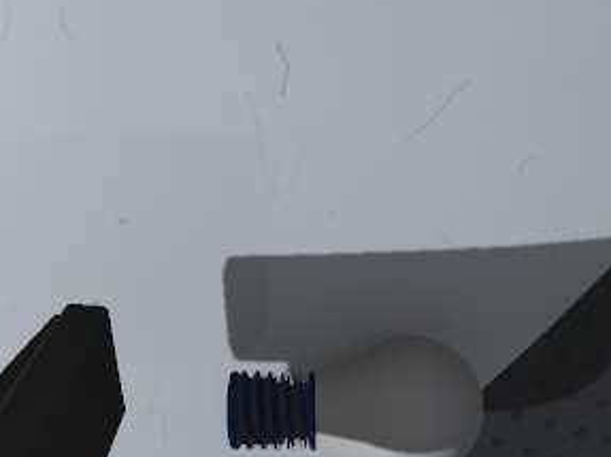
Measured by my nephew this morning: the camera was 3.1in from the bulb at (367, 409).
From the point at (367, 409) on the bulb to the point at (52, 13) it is 2.5in.
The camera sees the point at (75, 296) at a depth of 3.6in.
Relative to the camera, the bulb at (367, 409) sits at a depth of 3.1in.
